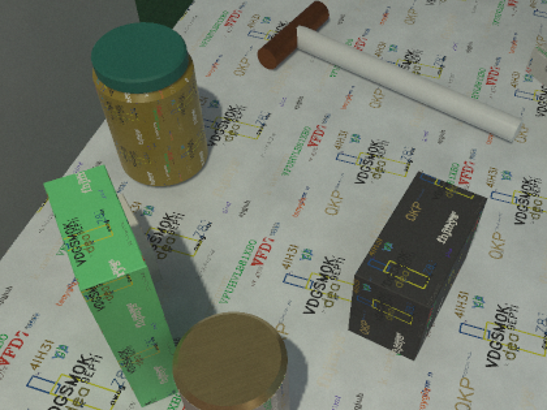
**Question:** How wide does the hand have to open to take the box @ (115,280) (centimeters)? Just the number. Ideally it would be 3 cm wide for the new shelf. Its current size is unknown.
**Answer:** 3.8

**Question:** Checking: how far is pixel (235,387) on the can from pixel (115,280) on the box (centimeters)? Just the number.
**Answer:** 9.7

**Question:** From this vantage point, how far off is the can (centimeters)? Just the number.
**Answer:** 40.2

